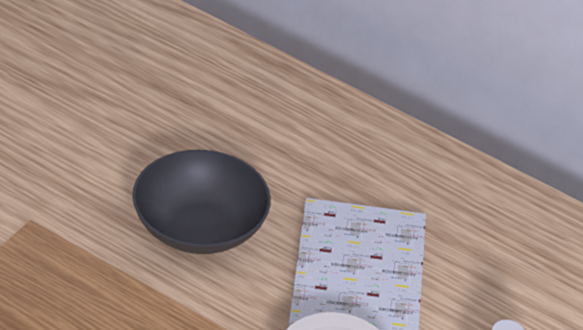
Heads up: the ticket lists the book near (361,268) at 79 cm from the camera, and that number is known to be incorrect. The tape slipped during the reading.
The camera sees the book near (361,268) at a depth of 176 cm.
